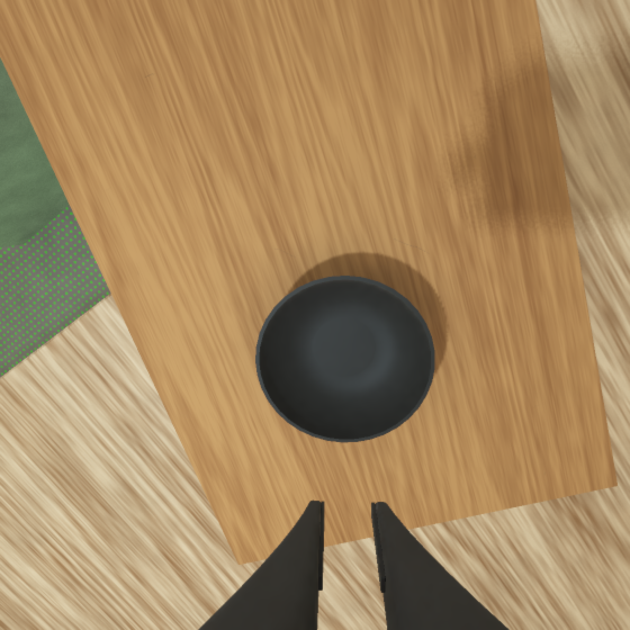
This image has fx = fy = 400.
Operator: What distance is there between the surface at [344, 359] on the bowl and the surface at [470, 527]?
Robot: 21.7 centimeters
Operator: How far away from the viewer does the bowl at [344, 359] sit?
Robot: 35 centimeters
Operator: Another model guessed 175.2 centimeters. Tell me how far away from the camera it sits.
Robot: 35 centimeters
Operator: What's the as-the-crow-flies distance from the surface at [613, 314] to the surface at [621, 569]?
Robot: 26.7 centimeters
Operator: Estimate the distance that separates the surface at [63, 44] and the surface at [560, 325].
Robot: 44.8 centimeters
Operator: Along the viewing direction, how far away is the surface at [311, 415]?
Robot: 34.4 centimeters
